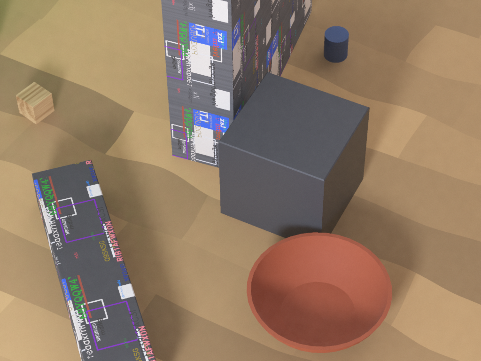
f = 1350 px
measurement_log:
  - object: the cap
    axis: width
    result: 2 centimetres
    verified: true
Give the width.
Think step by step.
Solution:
Real size ≈ 2.0 cm (your figure)
There's nothing to calculate: the width is 2.0 cm.
